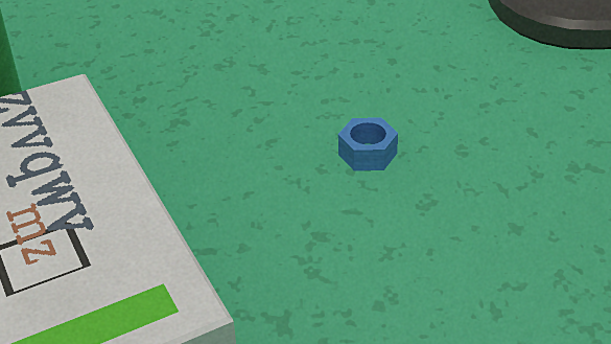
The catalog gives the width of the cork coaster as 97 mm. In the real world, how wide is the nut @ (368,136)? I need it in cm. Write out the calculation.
Distance ≈ 22.2 cm
Edges: (338, 144), (397, 144)
Apparent size = 397 − 338 = 59 px
Focal length ≈ 910 px
Real size = distance × apparent size ÷ focal length = 22.2 × 59 ÷ 910 = 1.4 cm
